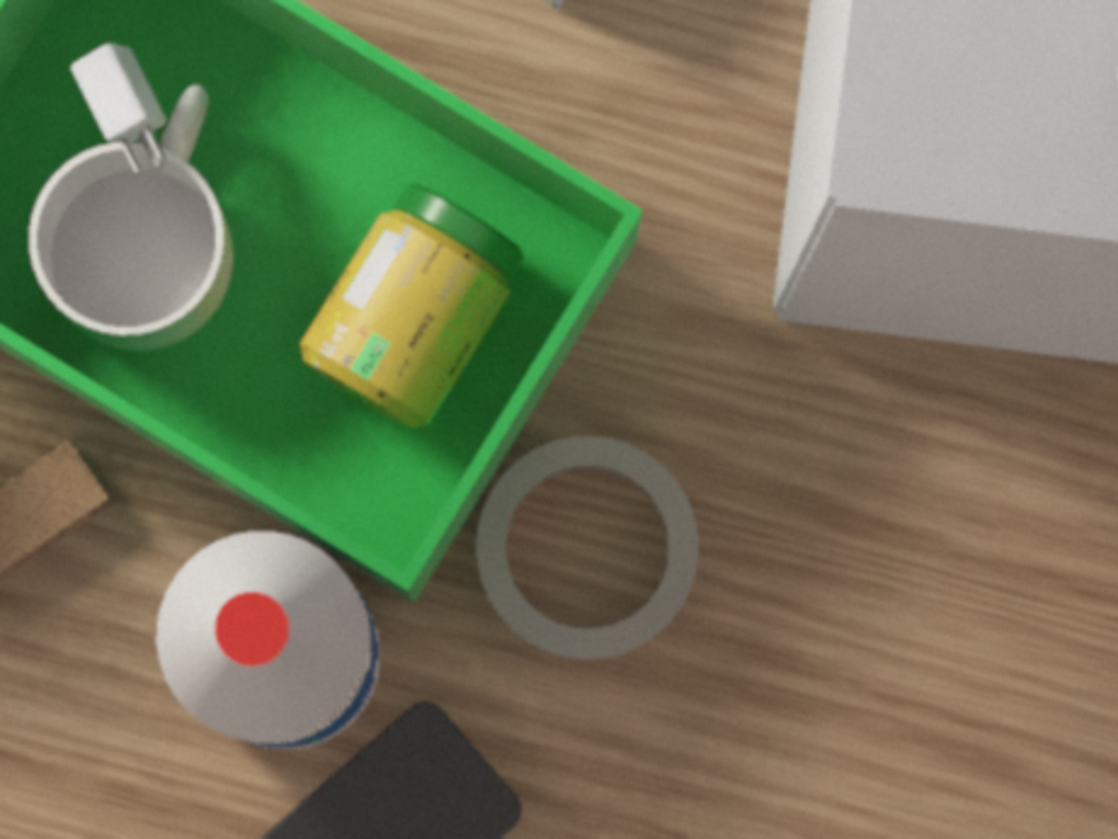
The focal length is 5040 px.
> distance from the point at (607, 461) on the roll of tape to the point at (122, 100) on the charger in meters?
0.28
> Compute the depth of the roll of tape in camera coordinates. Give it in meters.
2.34
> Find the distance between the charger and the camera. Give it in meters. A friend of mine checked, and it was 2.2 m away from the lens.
2.2
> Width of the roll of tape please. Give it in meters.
0.1
